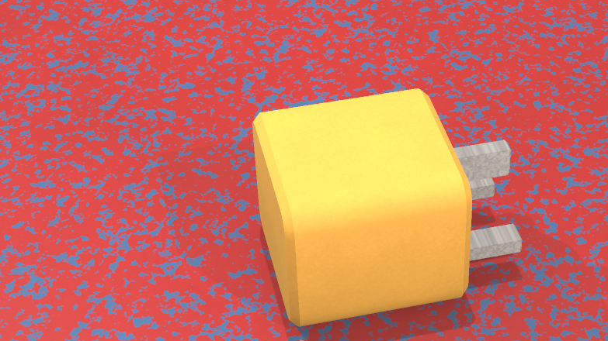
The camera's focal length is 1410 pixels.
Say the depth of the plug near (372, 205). The plug near (372, 205) sits about 31.8cm away.
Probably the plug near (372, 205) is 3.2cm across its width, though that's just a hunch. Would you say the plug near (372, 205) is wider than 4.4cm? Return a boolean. True
